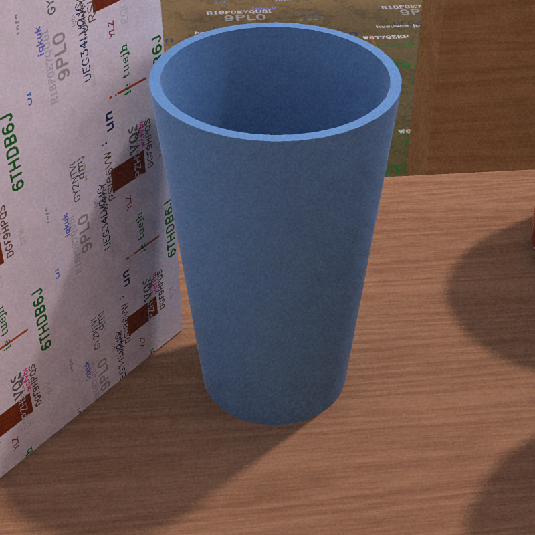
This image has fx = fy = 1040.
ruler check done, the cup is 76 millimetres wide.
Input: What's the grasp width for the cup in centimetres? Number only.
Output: 7.6
